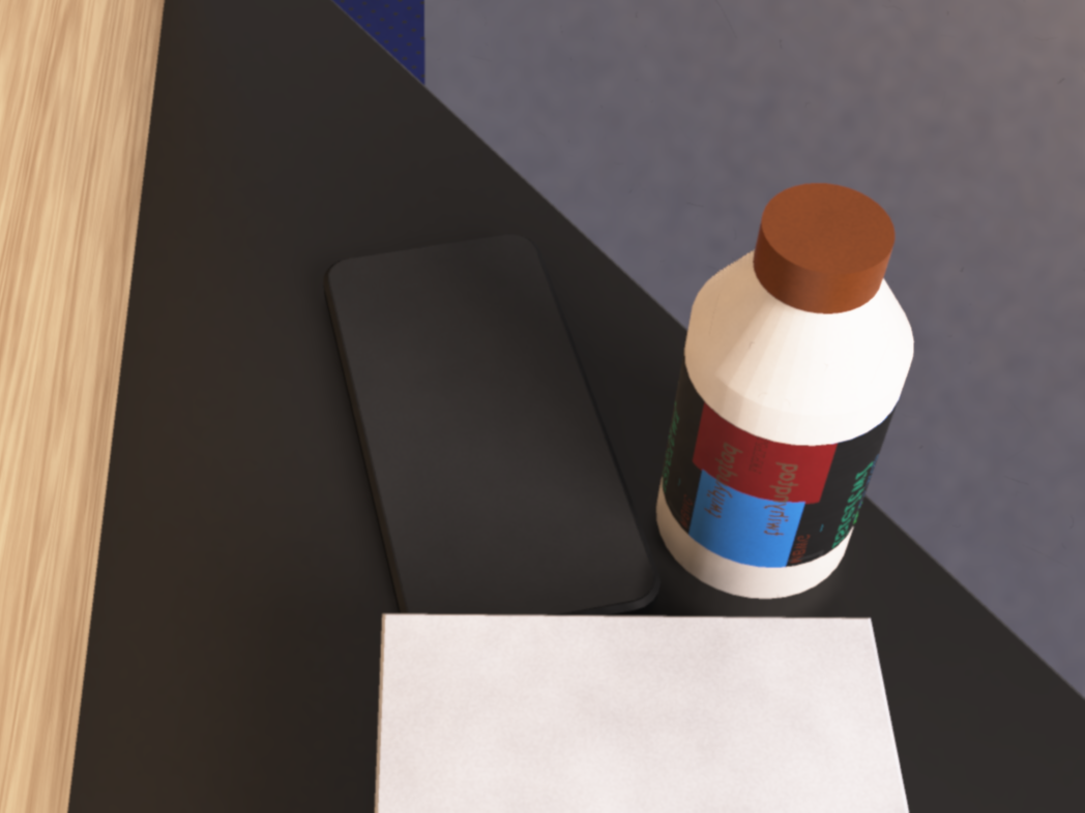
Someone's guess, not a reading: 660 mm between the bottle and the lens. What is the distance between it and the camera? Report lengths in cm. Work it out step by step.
Physical size: about 5.2 cm
Edge pixels: (683, 355), (890, 424)
Apparent size = sqrt((890 - 683)^2 + (424 - 355)^2) = 218 px
Focal length: about 1550 px
Distance = focal length * physical size / apparent size = 1550 * 5.2 / 218 = 37.0 cm
